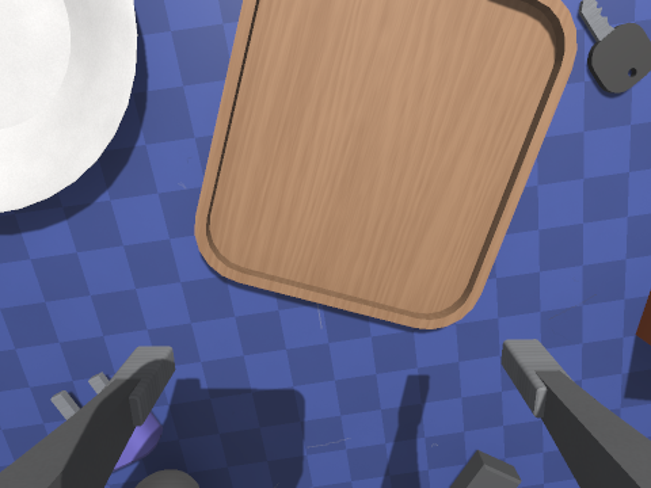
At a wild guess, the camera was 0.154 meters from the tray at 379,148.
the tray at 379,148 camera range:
0.215 meters
